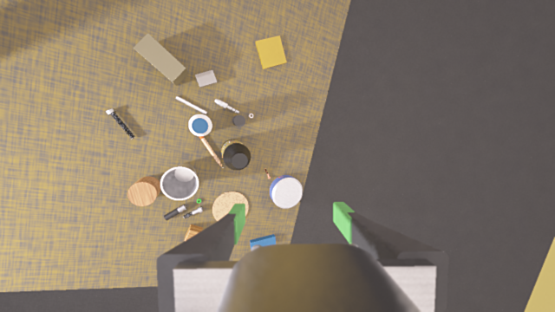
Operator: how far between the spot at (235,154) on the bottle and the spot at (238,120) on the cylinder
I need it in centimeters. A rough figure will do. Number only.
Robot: 11
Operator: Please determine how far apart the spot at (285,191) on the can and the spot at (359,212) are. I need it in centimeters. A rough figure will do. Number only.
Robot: 131
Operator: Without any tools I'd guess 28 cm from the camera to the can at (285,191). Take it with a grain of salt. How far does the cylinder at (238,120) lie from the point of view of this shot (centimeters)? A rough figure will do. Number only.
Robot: 46
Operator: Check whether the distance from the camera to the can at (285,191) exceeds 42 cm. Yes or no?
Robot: yes
